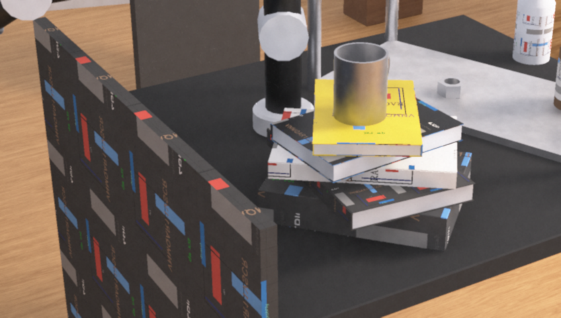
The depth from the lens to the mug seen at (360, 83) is 1.35 meters.
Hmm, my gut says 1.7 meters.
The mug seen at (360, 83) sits 1.35 meters from the camera.
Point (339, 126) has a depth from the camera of 1.38 meters.
